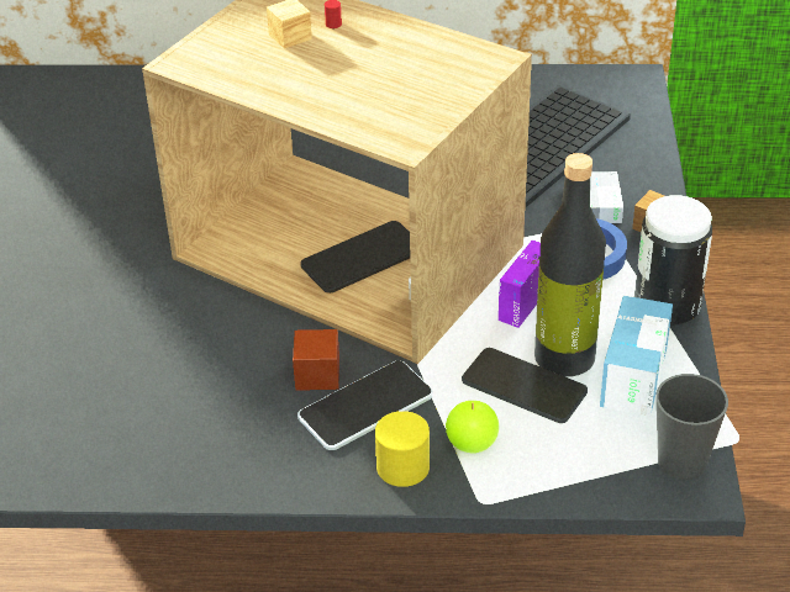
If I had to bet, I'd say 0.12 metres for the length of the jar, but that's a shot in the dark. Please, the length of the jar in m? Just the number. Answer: 0.13
